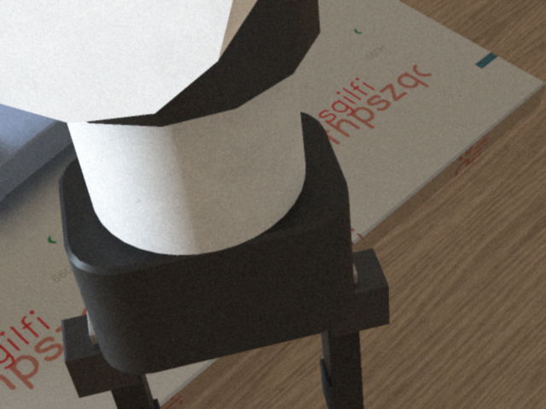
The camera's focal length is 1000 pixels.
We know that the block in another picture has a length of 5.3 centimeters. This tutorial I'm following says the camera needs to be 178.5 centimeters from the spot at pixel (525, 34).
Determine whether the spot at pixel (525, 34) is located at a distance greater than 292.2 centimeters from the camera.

no

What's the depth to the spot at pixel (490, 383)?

about 165.7 centimeters

